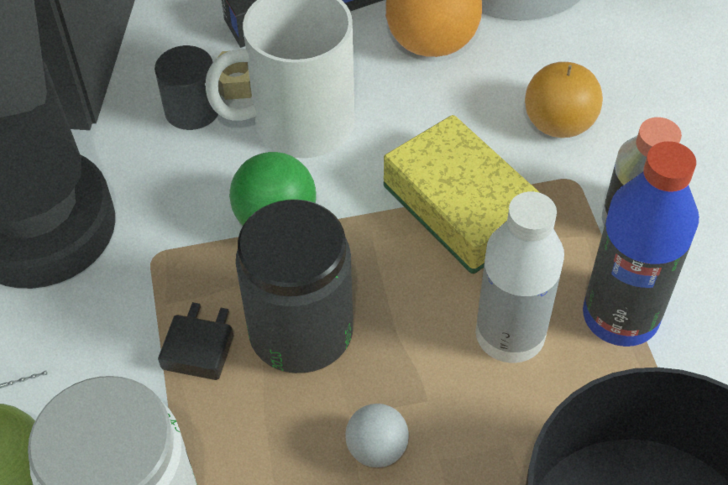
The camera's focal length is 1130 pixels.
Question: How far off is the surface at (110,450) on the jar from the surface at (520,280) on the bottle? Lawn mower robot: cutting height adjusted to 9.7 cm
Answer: ~27.9 cm.

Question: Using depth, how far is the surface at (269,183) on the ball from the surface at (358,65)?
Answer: ~20.5 cm.

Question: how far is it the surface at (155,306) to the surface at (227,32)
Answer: ~29.6 cm.

